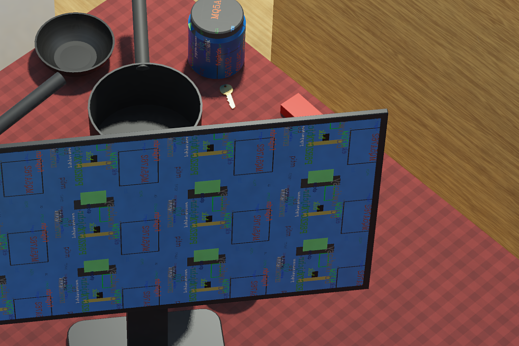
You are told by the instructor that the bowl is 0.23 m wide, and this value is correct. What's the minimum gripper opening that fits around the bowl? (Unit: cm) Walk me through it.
Real span = 23.0 cm (from the question)
No estimate is needed, so the answer is 23.0 cm.
